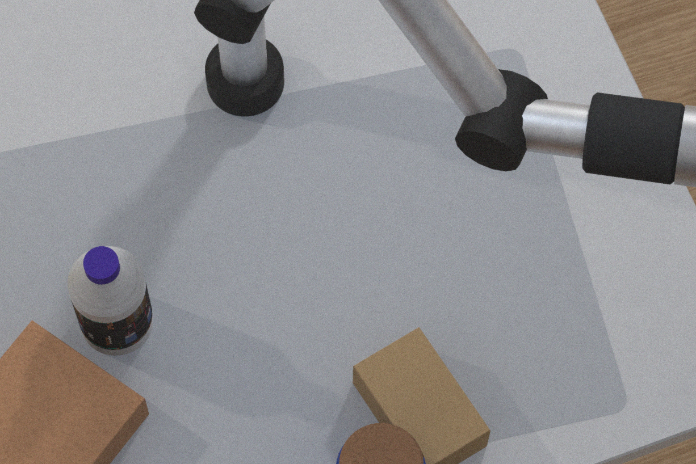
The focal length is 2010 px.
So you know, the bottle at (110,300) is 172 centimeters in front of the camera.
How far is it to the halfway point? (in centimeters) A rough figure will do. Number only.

86

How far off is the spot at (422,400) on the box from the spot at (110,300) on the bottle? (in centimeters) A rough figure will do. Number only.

28

